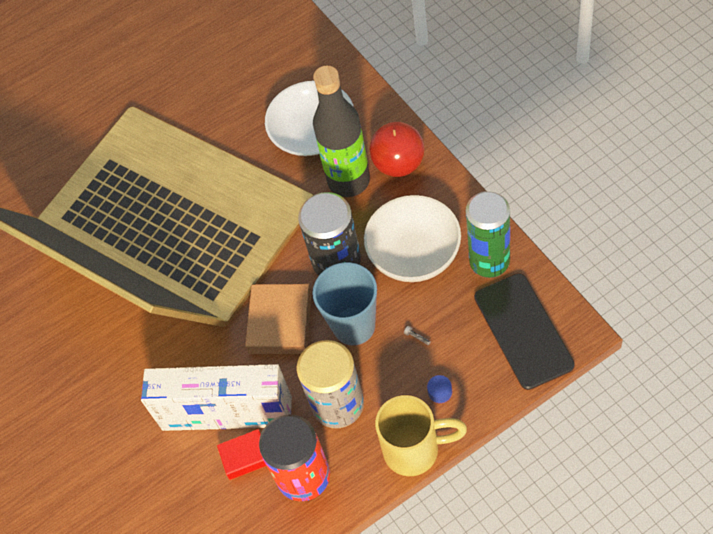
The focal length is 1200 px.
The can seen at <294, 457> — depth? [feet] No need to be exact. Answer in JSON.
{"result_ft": 4}
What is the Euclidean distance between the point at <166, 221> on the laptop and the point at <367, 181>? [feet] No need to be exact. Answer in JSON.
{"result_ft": 1}
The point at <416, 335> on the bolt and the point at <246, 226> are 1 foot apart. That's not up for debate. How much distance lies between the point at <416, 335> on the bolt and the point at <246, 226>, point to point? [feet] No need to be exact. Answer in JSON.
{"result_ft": 1}
